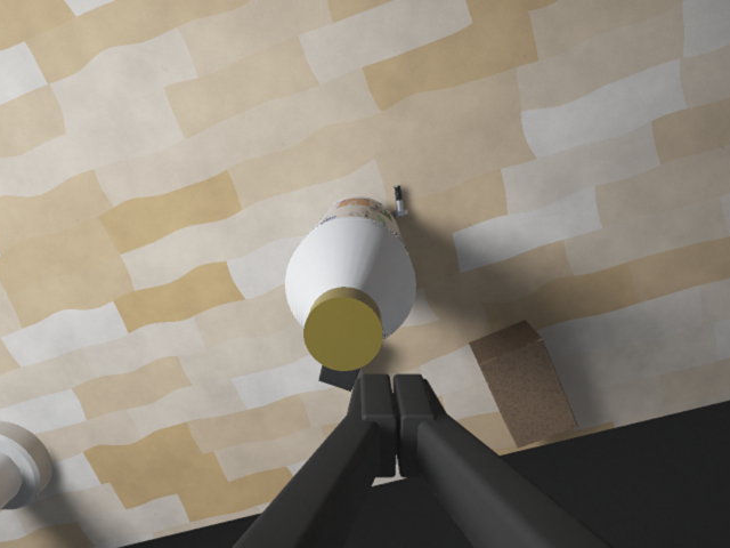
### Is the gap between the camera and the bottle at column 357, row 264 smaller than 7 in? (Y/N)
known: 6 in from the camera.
Y

